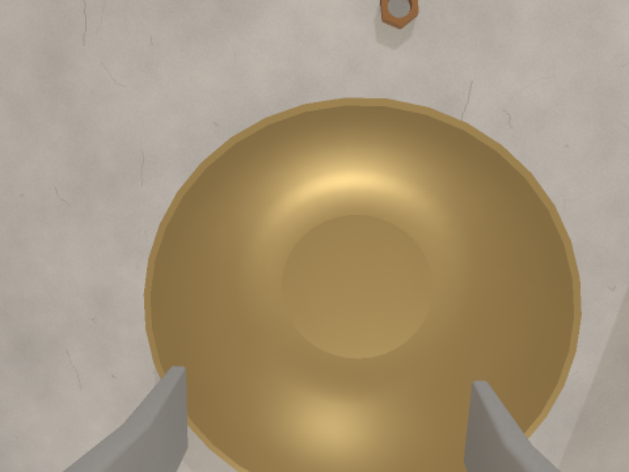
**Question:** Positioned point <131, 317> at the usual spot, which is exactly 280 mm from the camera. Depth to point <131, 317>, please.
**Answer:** 280 mm

